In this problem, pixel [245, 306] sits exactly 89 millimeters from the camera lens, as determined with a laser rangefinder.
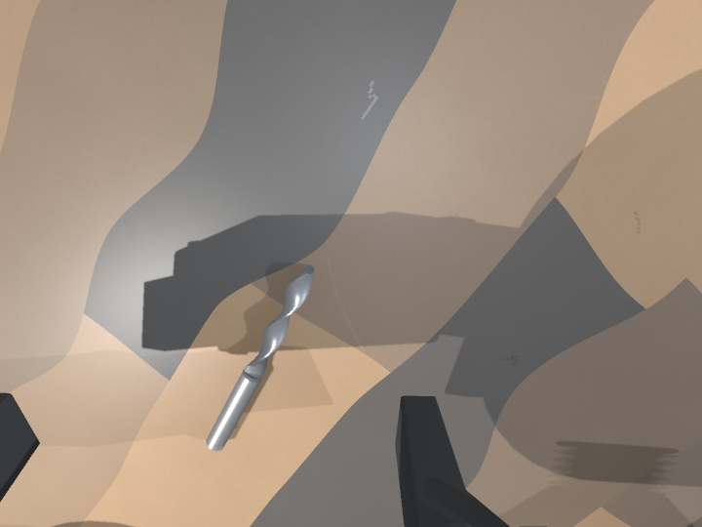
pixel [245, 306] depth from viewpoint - 89 millimeters.
